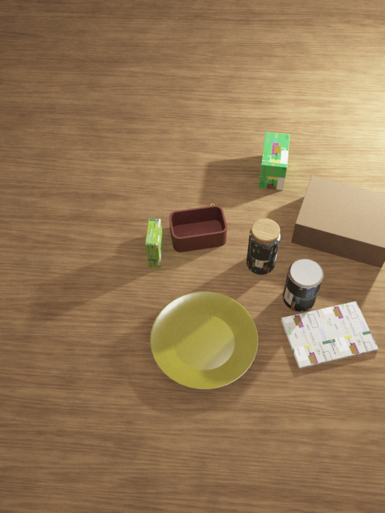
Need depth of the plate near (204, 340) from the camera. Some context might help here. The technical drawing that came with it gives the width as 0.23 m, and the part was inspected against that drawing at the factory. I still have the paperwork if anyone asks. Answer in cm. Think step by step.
Real size = 23.0 cm (from the question)
Endpoints: (150, 340), (257, 340)
Apparent size = 257 − 150 = 107 px
Focal length ≈ 550 px
Depth = focal length × real size / apparent size = 550 × 23.0 / 107 = 118.2 cm
